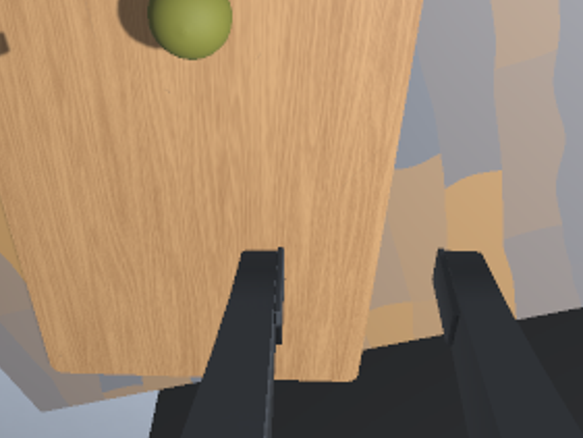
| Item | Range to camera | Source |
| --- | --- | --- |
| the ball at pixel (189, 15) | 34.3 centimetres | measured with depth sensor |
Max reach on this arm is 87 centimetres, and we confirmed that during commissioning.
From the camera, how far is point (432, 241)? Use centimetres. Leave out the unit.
51
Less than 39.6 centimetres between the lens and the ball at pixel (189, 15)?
Yes.
